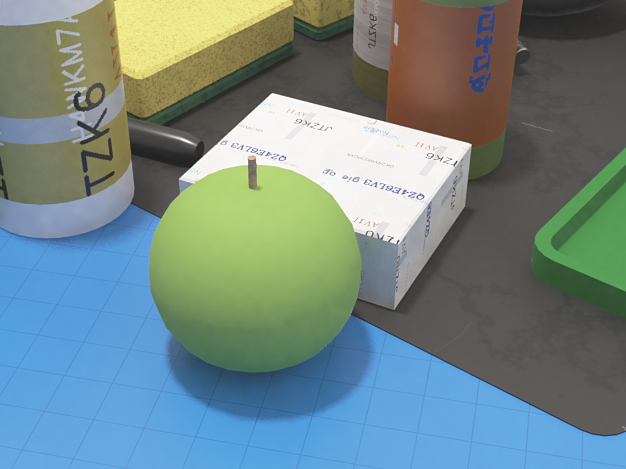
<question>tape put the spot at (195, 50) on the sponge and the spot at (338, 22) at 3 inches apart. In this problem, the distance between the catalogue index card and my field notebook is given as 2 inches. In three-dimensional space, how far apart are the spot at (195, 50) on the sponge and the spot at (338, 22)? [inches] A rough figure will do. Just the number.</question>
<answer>3</answer>
